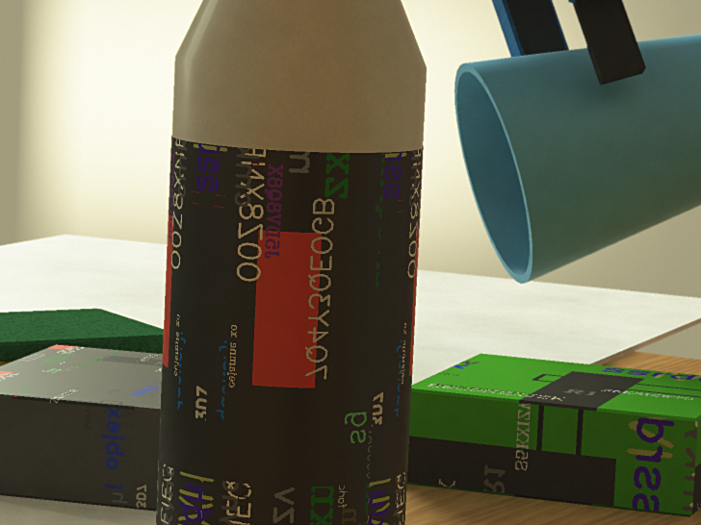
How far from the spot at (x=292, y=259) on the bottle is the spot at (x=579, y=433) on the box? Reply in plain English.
Approximately 0.18 meters.
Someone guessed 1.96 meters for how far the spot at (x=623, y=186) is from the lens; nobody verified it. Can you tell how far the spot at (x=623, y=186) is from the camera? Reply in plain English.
I'd estimate 0.91 meters.
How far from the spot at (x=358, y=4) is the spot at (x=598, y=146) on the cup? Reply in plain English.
Close to 0.32 meters.
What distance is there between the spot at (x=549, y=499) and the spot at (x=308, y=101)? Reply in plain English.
0.21 meters
